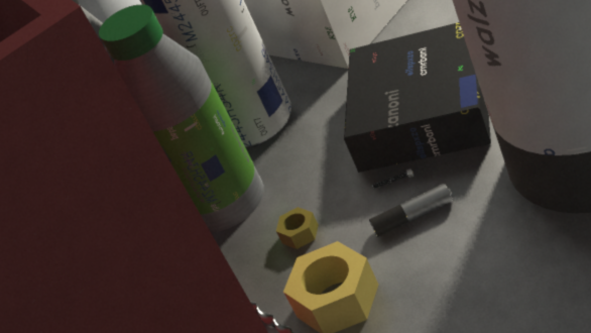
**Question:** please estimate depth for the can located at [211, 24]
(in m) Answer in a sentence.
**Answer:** In camera coordinates, the can located at [211, 24] has a depth of 0.625 metres.

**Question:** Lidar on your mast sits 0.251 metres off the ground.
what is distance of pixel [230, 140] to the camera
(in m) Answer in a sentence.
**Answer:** The distance between the lens and pixel [230, 140] is 0.617 metres.

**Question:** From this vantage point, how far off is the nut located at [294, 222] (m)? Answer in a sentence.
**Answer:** The nut located at [294, 222] has a depth from the camera of 0.615 metres.

